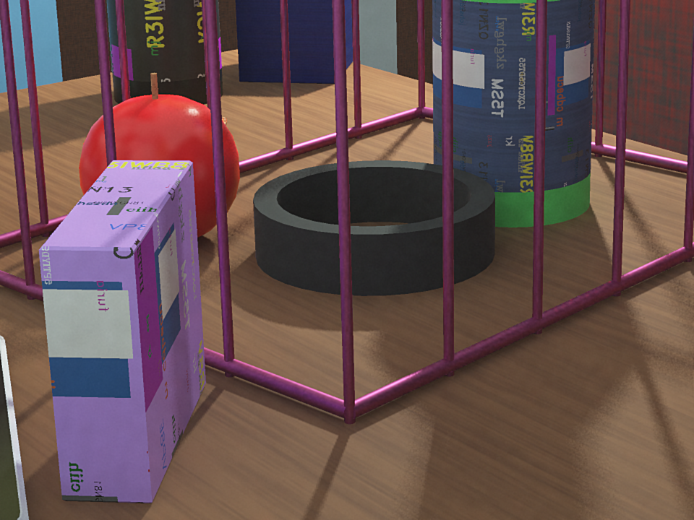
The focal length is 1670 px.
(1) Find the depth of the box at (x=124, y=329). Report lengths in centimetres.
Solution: Somewhere near 45.1 centimeters.
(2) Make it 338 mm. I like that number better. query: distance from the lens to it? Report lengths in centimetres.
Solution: That's 45.1 centimeters.
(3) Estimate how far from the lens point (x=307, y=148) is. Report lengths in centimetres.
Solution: Roughly 78.9 centimeters from the viewpoint.
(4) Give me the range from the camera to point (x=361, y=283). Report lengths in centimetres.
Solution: About 61.5 centimeters.
